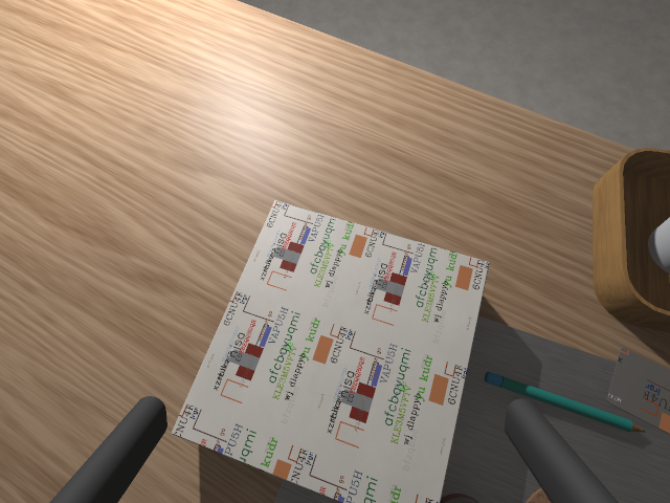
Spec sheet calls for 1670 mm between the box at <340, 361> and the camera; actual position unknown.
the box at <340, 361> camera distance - 303 mm.
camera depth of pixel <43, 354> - 370 mm.
